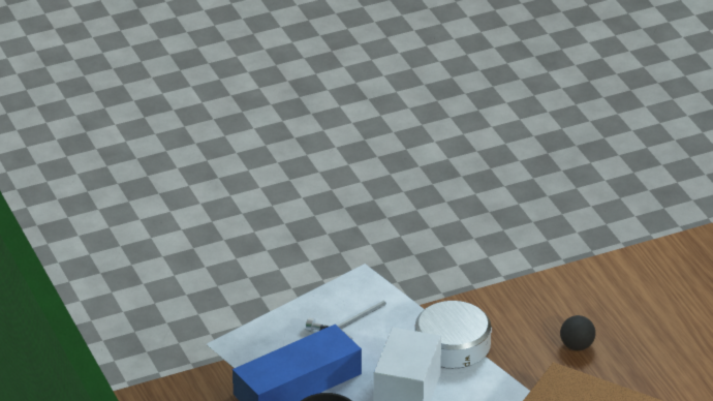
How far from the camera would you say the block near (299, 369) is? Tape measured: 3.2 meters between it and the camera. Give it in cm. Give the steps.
Depth ≈ 320.0 cm (given)
So the depth is 320.0 cm.
